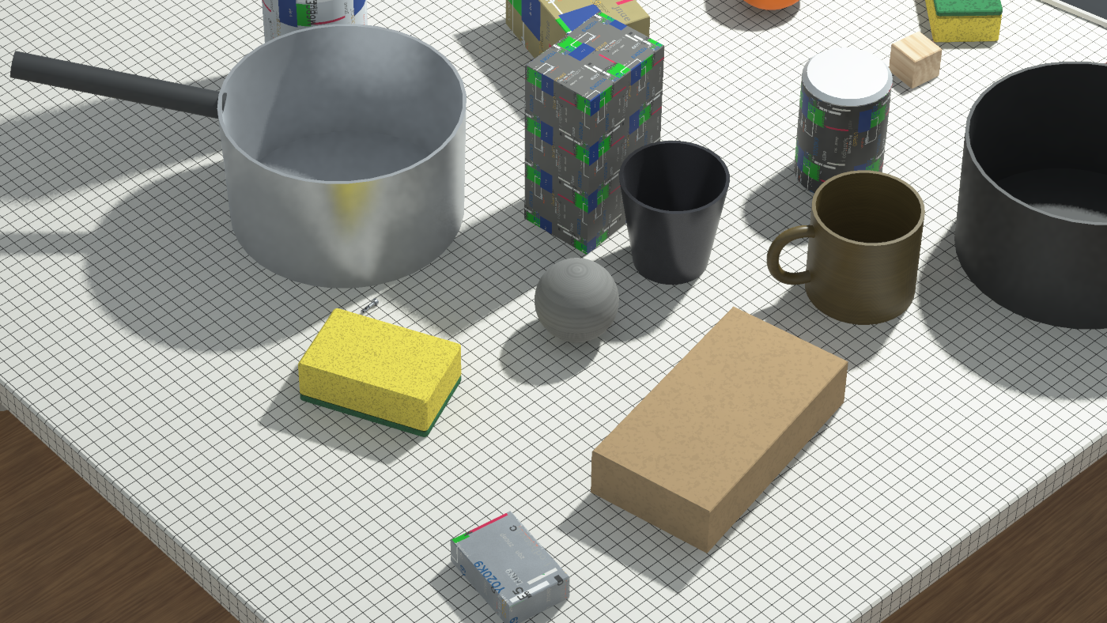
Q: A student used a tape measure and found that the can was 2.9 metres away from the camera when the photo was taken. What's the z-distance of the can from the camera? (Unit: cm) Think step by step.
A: Distance ~ 290.0 cm (your figure)
There's nothing to calculate: the depth is 290.0 cm.
